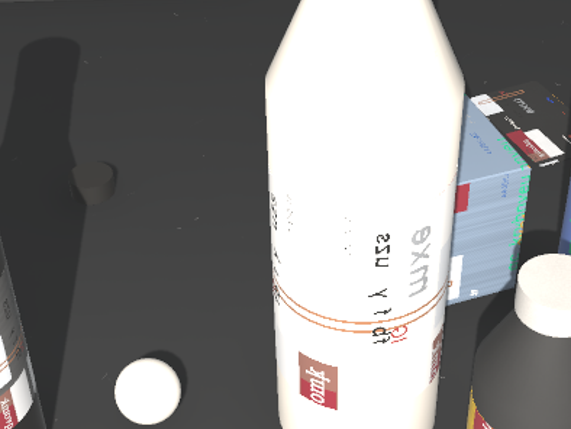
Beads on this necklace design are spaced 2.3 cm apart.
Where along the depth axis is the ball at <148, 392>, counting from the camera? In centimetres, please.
Somewhere near 52 centimeters.
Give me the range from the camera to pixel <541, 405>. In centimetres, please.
Somewhere near 40.2 centimeters.
